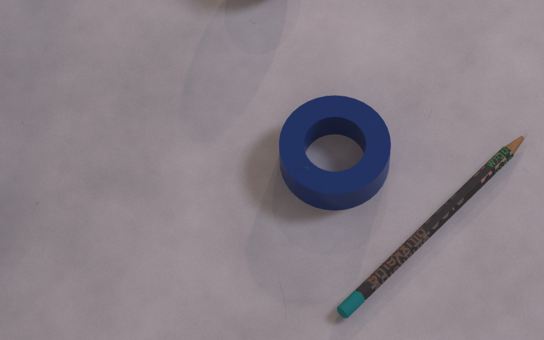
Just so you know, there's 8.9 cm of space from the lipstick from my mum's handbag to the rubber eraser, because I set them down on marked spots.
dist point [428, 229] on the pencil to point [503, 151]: 6 cm.
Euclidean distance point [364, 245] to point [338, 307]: 4.1 cm.
